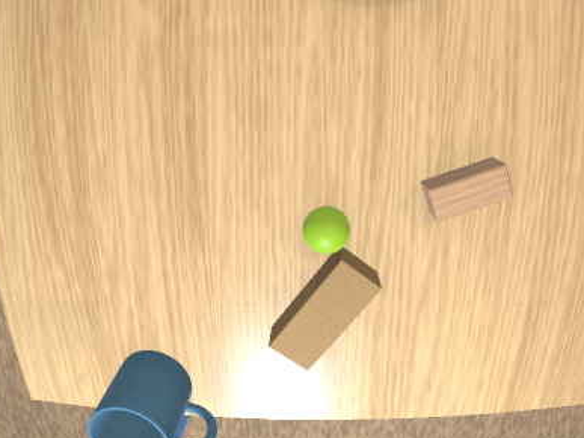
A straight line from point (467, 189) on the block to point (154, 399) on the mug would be 32.5 cm long.
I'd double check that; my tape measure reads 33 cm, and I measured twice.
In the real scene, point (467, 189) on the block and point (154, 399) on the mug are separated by 33 cm, point to point.
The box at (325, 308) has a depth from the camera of 41.2 cm.
